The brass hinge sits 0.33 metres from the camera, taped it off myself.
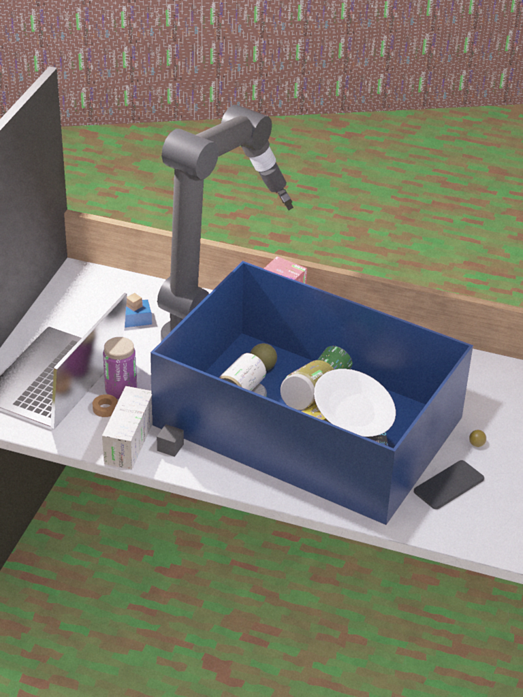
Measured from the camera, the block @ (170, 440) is 3.21 metres away.
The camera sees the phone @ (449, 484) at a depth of 3.18 metres.
